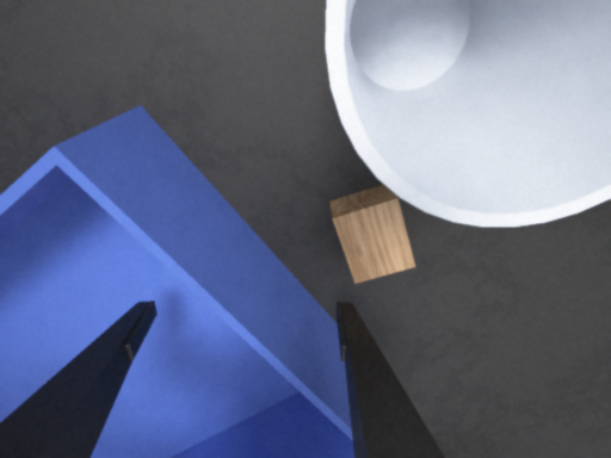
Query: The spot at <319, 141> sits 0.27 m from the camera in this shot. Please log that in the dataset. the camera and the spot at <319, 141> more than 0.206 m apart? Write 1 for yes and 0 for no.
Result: 1
